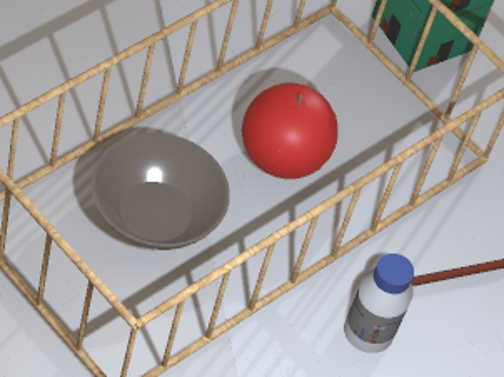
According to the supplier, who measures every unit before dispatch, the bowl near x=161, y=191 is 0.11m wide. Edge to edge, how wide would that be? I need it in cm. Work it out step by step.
Physical span = 11.0 cm (given)
So the width is 11.0 cm.
